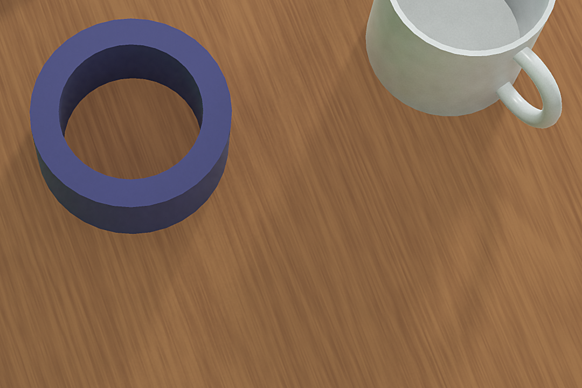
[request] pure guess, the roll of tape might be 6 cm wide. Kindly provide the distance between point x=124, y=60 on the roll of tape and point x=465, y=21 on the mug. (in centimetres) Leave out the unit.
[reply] 20
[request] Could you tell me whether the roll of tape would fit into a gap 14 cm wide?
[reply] Yes.
